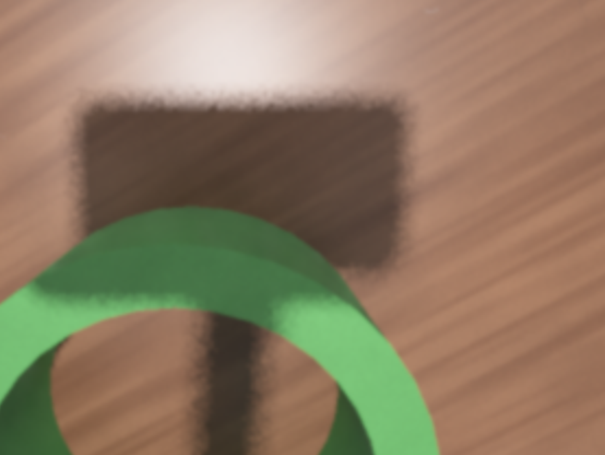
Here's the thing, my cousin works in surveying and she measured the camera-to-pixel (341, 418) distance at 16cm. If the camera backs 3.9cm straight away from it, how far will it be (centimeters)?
19.9
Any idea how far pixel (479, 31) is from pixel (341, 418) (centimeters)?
10.1
